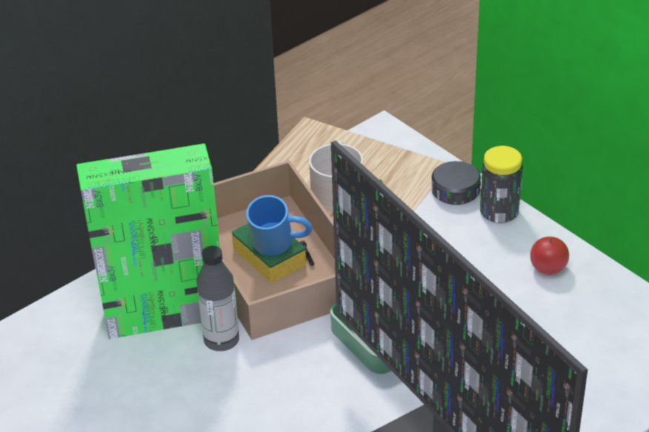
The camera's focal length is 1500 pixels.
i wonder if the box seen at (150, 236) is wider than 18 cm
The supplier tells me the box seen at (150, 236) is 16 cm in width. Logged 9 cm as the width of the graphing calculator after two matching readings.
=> No
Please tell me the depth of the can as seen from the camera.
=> Depth: 215 cm.
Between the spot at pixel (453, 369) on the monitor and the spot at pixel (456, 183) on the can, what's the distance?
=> I get 55 cm.
